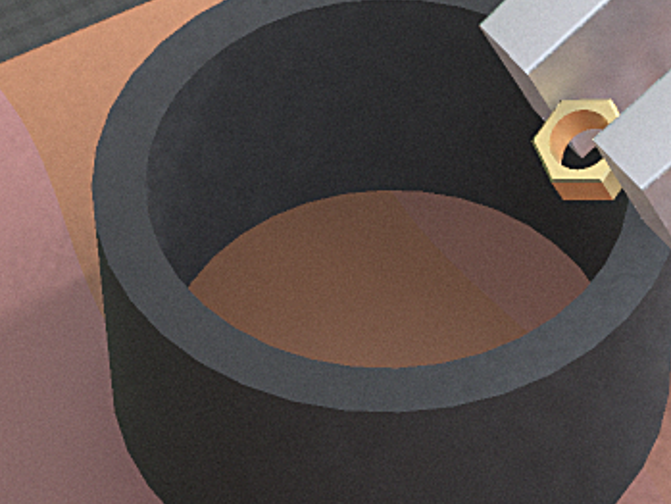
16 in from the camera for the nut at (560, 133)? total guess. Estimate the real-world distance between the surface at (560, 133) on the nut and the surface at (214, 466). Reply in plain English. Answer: Straight-line distance, the surface at (560, 133) on the nut to the surface at (214, 466): 8.3 in.
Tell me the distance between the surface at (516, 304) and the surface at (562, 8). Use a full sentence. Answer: The direct distance between the surface at (516, 304) and the surface at (562, 8) works out to 10.2 in.
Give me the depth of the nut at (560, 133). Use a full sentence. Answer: The camera is separated from the nut at (560, 133) by 17.4 in.
